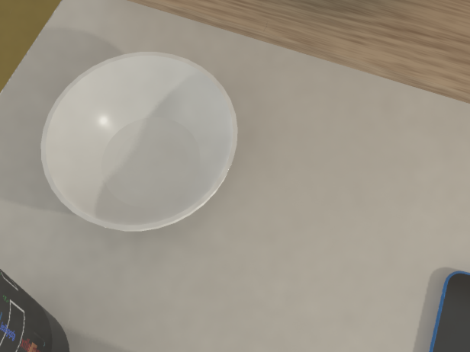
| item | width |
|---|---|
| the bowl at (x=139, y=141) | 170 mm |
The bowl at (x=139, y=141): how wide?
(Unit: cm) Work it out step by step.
True size = 17.0 cm (from the question)
So the width is 17.0 cm.
